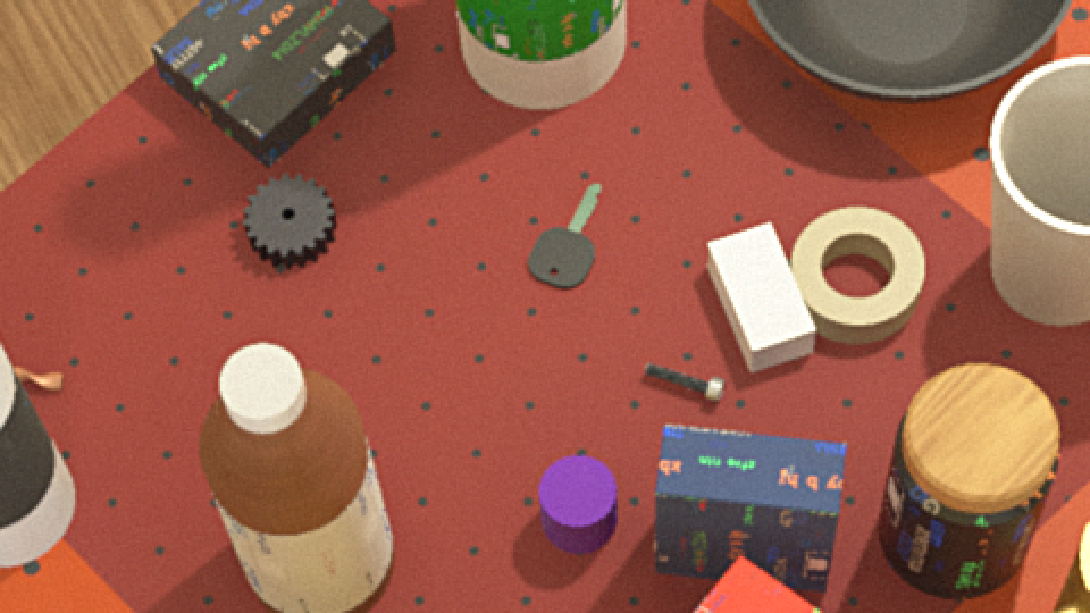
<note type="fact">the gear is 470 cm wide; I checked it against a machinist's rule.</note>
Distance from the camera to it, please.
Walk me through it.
470 cm can't be right, so I'll go by the picture.
True size ≈ 4.0 cm
Opposite edges: (246, 229), (334, 214)
Size in the image = √((334 - 246)² + (229 - 214)²) = 89 px
Focal length ≈ 2580 px
Distance = focal length · true size / size in the image = 2580 · 4.0 / 89 = 116.0 cm
